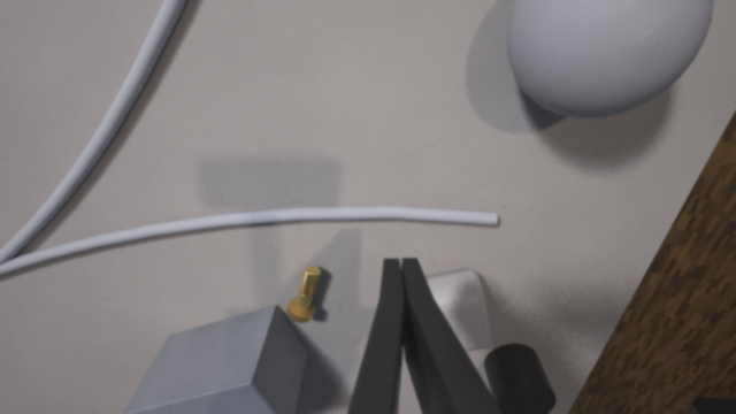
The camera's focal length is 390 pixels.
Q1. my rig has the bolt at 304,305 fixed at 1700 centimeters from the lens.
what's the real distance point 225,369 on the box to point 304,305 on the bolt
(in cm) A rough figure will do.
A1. 5 centimeters

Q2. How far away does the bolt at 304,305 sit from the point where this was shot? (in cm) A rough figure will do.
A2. It looks closer to 21 centimeters, so I'd double-check that 1700 centimeters.

